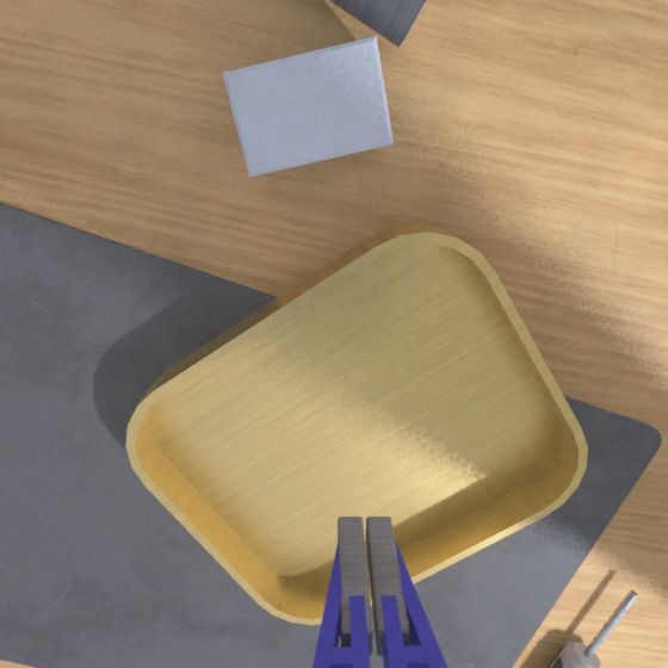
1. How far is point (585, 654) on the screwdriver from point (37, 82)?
Roughly 15.4in.
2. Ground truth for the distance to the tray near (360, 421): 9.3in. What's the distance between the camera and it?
9.3in.
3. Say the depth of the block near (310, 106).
Roughly 6.5in.
